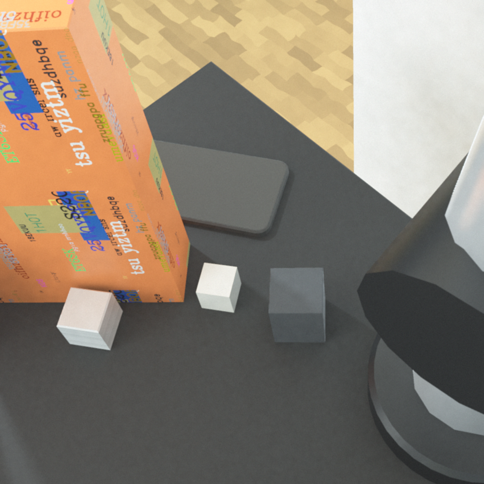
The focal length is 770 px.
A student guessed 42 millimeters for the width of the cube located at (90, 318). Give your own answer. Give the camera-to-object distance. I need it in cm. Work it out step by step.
Real span ≈ 4.4 cm
Edges: (63, 309), (117, 326)
Span in pixels = √((117 − 63)² + (326 − 309)²) = 57 px
Distance = focal length × real span / span in pixels = 770 × 4.4 / 57 = 59.4 cm
